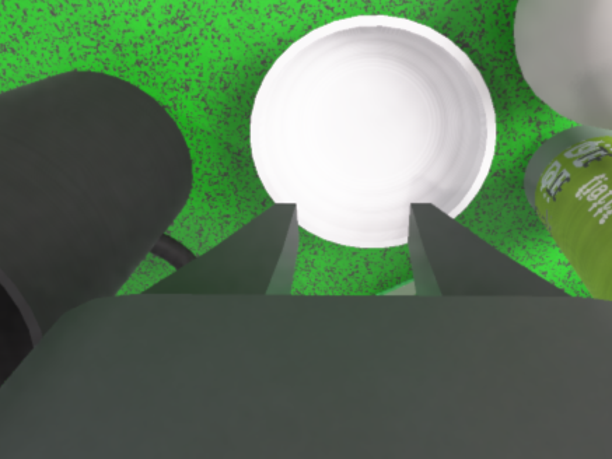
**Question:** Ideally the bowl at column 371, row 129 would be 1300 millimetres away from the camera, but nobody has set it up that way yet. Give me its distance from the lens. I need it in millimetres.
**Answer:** 182 millimetres

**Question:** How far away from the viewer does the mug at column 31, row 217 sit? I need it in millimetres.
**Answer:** 120 millimetres

